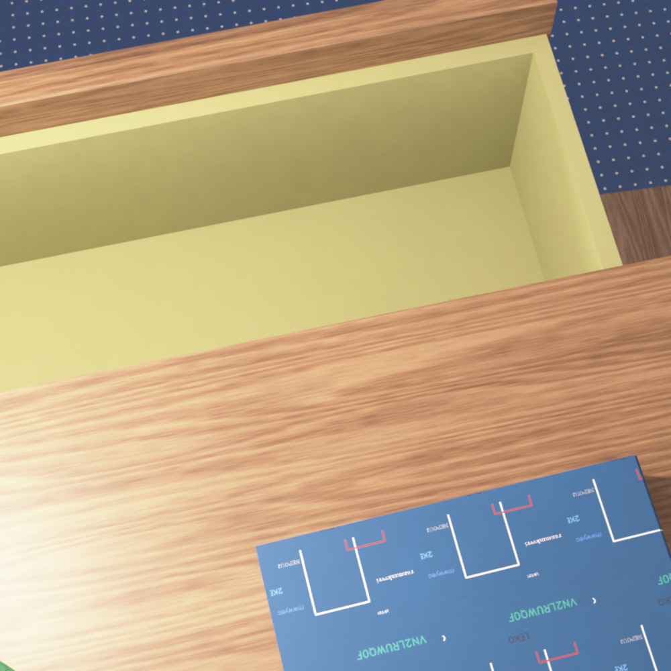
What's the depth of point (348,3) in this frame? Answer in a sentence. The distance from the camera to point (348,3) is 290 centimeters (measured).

The distance from the camera to point (348,3) is 290 centimeters.

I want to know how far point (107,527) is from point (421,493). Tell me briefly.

Straight-line distance, point (107,527) to point (421,493): 13.7 centimeters.

